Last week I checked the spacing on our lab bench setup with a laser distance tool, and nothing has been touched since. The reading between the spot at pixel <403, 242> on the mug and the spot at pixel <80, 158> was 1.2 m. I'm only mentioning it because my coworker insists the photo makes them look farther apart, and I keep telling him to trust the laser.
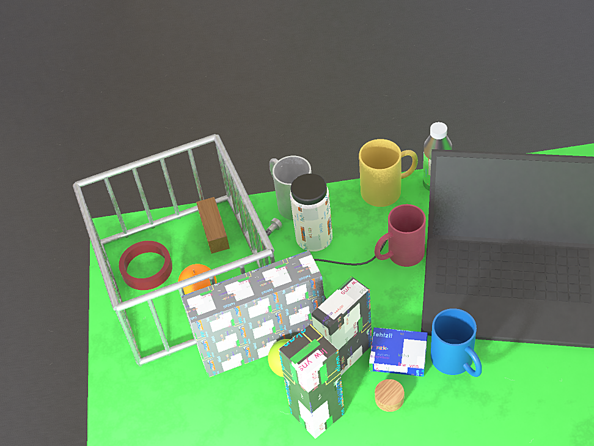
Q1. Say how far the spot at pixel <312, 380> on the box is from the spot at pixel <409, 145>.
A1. 1.22 m

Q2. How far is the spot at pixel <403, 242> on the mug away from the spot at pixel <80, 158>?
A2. 1.2 m

